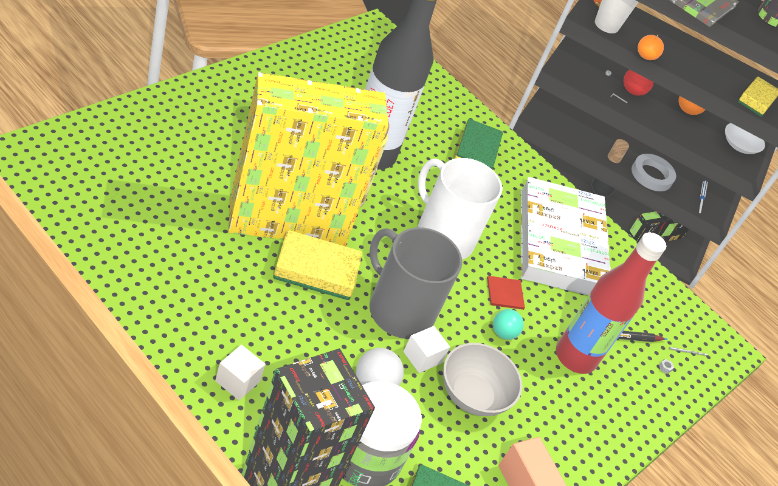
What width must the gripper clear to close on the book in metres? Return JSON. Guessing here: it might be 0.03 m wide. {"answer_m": 0.13}
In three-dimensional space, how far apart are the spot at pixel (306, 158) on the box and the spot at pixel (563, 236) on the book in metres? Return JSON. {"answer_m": 0.42}
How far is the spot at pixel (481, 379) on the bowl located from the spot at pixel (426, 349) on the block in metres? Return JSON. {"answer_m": 0.09}
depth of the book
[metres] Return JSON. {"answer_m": 1.47}
